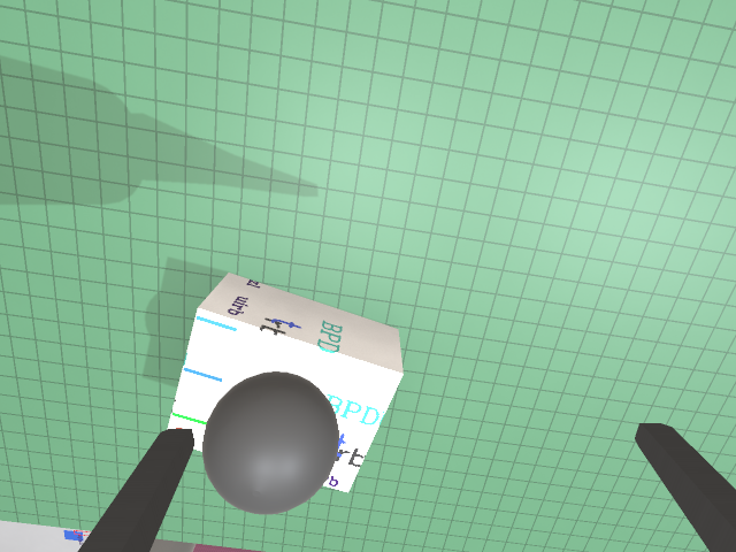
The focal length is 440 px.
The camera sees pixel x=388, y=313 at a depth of 234 millimeters.
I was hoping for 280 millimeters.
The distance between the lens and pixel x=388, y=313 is 234 millimeters.
